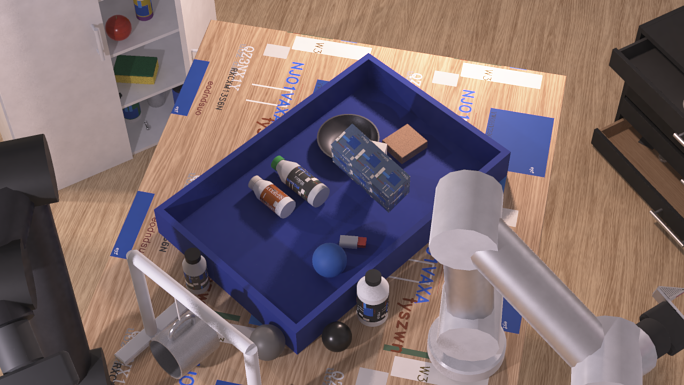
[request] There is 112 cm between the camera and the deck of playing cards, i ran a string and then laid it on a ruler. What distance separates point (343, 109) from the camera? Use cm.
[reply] roughly 260 cm
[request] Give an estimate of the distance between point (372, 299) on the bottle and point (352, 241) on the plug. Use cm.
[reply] roughly 20 cm
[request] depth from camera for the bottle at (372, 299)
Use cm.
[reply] roughly 220 cm
